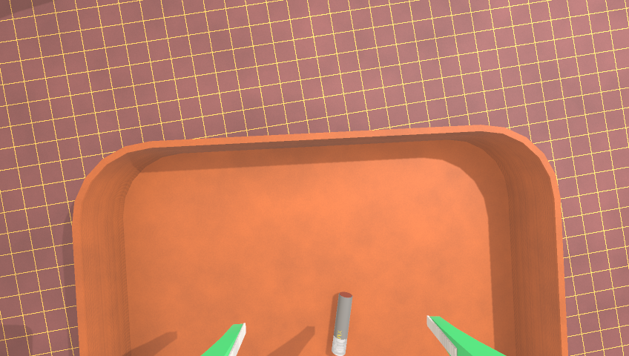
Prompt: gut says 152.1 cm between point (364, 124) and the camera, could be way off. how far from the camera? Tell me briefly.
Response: Relative to the camera, point (364, 124) sits at a depth of 21.7 cm.

